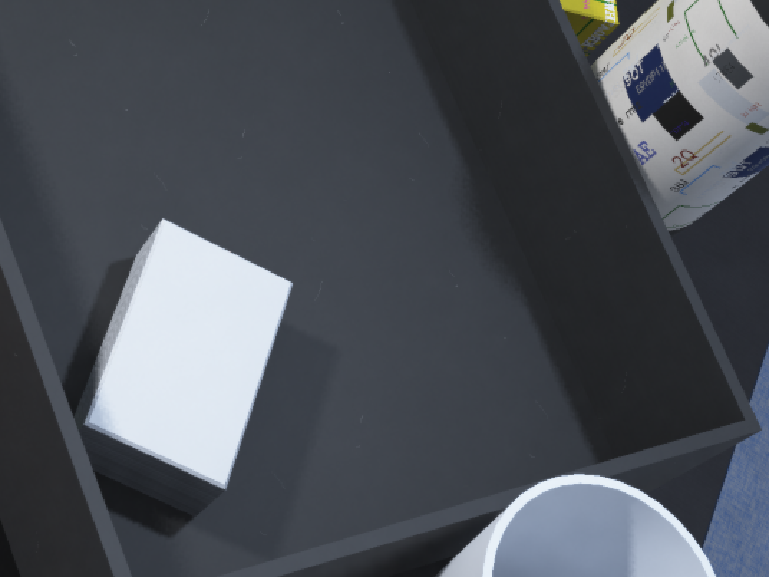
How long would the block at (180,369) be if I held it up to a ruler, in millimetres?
approximately 92 mm
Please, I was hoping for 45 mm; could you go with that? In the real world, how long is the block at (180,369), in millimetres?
approximately 92 mm
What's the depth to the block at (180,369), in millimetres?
approximately 550 mm
